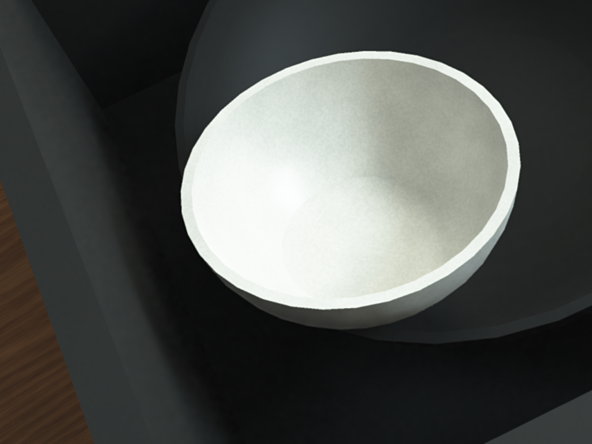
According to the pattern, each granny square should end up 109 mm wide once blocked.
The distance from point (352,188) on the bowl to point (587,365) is 118 mm.
